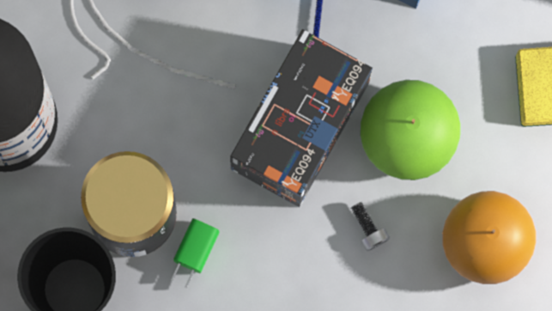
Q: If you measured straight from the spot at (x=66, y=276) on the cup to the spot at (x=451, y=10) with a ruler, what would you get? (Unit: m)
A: 0.4 metres.
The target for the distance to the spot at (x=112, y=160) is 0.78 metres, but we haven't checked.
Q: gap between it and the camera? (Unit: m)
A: 2.26 metres.
